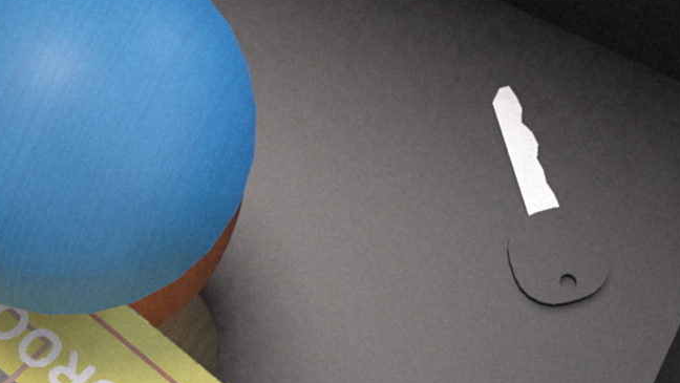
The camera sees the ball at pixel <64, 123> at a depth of 46 cm.
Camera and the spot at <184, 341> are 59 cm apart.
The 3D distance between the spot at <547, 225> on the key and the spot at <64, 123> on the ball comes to 21 cm.
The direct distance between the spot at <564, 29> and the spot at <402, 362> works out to 9 cm.
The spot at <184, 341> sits 59 cm from the camera.
